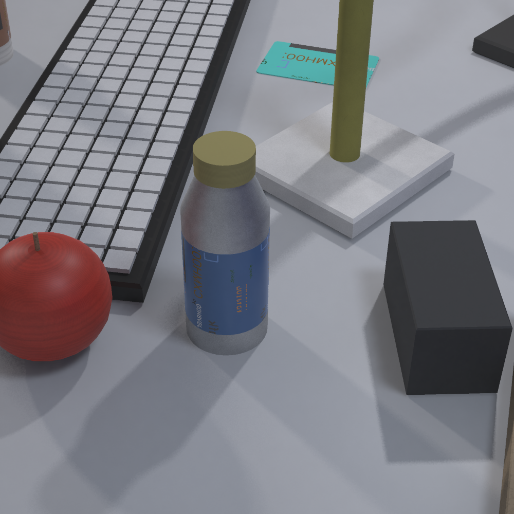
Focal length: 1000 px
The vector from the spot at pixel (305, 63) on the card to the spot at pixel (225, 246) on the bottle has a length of 331mm.
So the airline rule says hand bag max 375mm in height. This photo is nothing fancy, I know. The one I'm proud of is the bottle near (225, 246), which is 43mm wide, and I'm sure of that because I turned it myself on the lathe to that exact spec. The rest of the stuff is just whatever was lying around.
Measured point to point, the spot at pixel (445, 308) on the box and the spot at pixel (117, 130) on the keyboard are 279mm apart.
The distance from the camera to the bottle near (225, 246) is 480mm.
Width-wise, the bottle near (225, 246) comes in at 43mm.
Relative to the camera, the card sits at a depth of 770mm.
